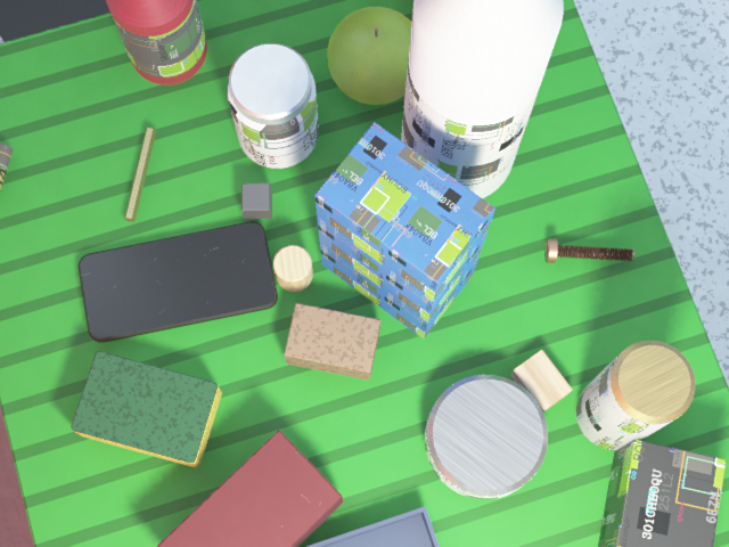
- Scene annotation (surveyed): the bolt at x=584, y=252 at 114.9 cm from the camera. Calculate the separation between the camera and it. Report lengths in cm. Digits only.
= 114.9
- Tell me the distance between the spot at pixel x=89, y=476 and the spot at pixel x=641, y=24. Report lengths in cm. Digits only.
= 159.8
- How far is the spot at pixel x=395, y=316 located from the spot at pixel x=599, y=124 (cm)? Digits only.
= 28.2
